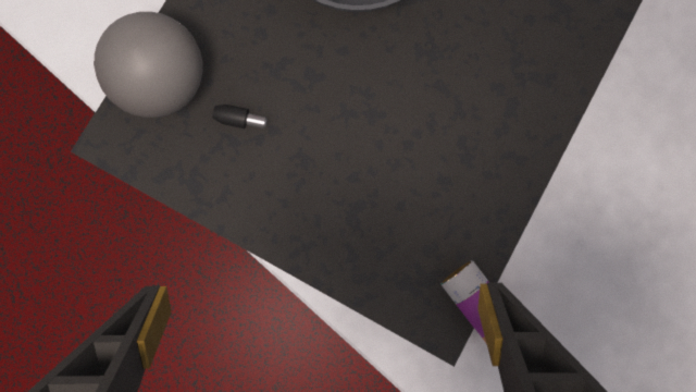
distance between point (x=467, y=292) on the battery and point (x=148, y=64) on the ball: 24 cm
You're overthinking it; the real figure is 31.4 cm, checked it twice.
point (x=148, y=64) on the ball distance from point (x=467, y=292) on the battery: 31.4 cm
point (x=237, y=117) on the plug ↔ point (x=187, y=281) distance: 102.1 cm
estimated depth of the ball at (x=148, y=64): 51 cm
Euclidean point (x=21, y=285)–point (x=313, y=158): 119.1 cm
